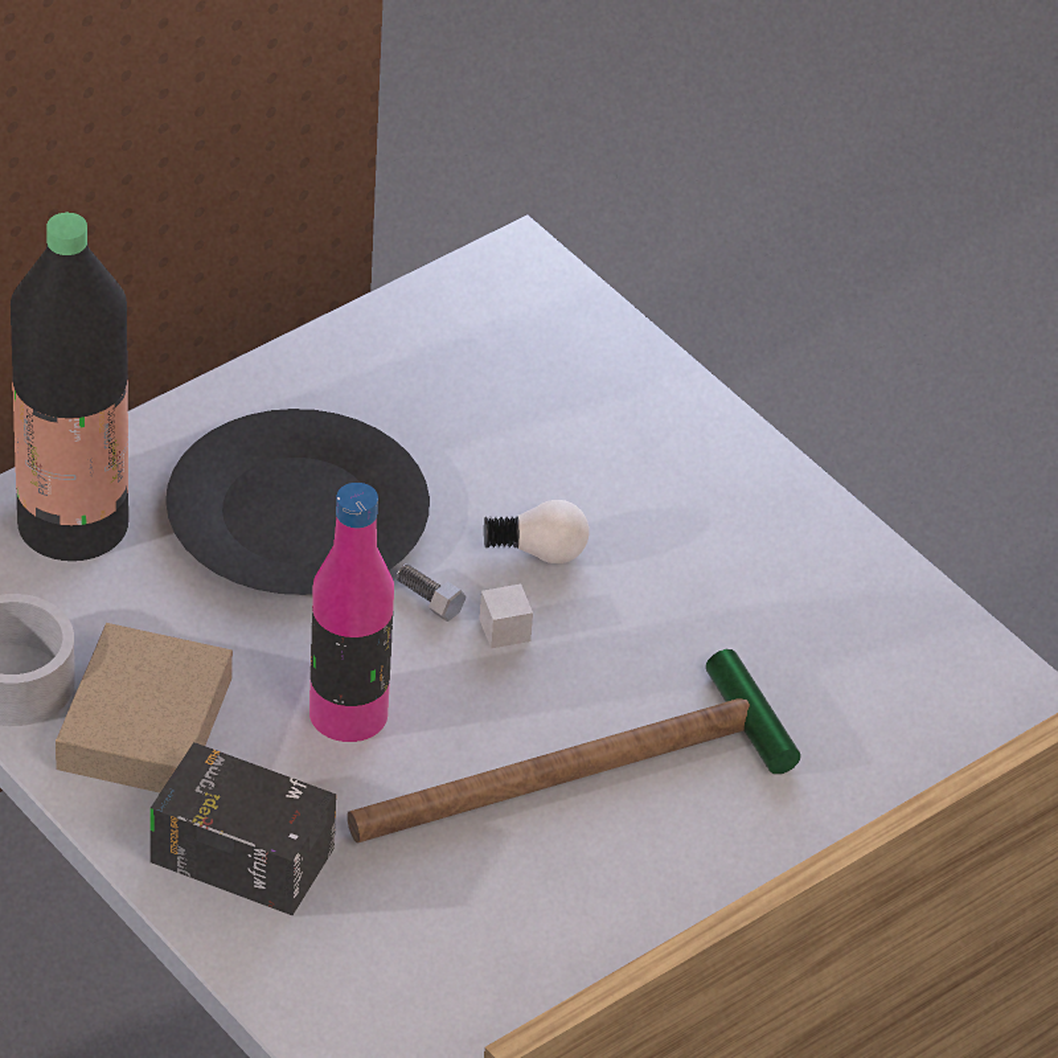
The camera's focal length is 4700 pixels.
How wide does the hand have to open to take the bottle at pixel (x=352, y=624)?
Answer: The span of the bottle at pixel (x=352, y=624) from edge to edge is 6 centimetres.
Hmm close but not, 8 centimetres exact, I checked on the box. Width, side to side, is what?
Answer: The bottle at pixel (x=352, y=624) measures 8 centimetres across.
